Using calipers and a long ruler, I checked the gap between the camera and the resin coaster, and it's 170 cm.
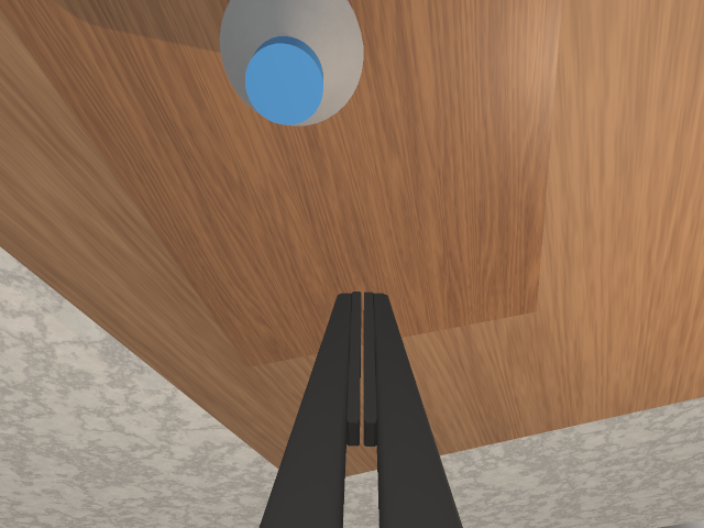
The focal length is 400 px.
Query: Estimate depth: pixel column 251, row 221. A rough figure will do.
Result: ~38 cm.
